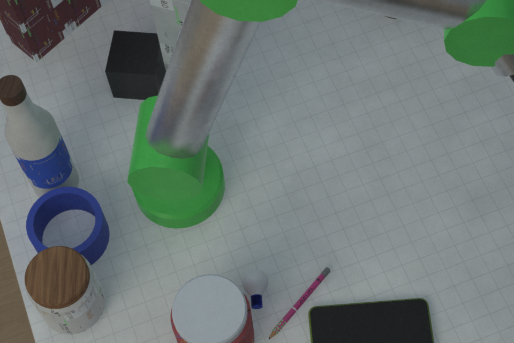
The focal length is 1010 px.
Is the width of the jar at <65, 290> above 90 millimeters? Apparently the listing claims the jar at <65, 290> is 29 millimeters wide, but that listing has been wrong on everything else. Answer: no
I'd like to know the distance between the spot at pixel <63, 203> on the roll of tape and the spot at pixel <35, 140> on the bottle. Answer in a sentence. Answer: It comes to 132 millimeters.
